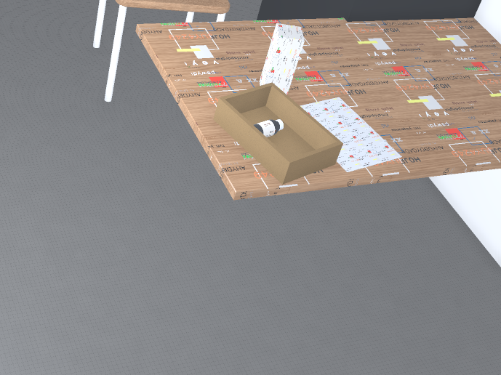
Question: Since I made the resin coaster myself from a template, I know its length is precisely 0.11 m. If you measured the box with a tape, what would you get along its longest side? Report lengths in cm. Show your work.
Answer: Depth ≈ 263.4 cm
Opposite edges: (275, 84), (292, 25)
Apparent size = sqrt((292 - 275)^2 + (84 - 25)^2) = 61 px
Focal length ≈ 920 px
Physical size = depth * apparent size / focal length = 263.4 * 61 / 920 = 17.5 cm
